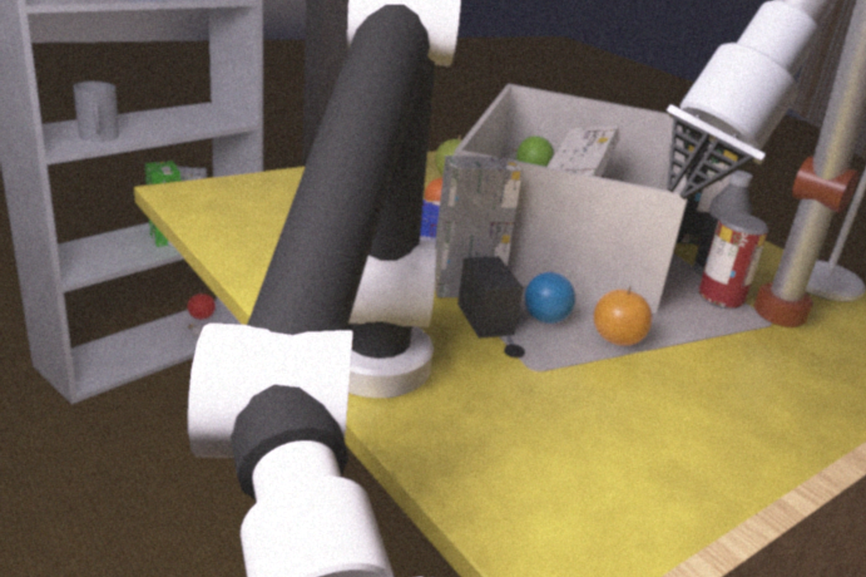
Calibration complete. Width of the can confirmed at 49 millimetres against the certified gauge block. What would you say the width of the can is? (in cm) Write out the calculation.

True size: about 4.9 cm (as stated)
Answer: 4.9 cm
